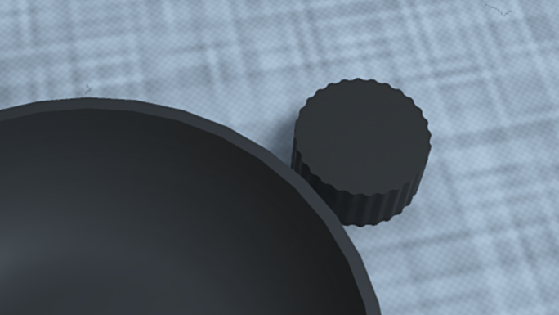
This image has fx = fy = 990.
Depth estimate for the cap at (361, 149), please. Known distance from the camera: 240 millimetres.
240 millimetres
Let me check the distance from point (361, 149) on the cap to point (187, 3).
75 millimetres
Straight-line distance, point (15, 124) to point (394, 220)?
95 millimetres
